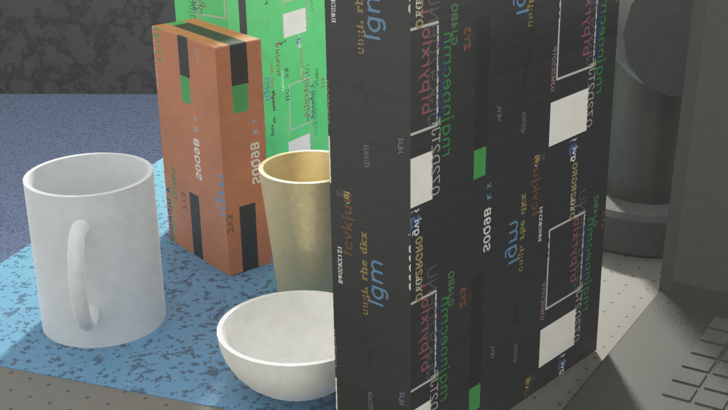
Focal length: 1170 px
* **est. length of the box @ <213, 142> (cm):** 18.7
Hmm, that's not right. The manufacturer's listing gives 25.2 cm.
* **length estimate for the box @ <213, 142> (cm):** 25.2
